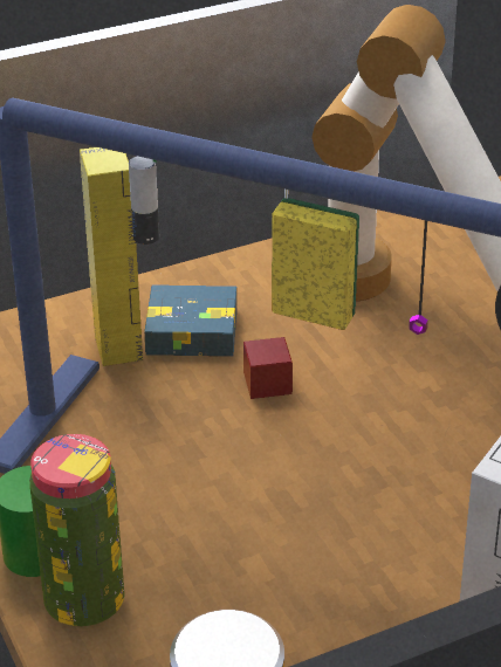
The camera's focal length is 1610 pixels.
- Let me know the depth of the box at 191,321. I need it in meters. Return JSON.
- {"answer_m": 1.527}
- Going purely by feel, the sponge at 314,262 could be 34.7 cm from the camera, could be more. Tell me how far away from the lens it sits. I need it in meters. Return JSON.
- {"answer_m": 1.202}
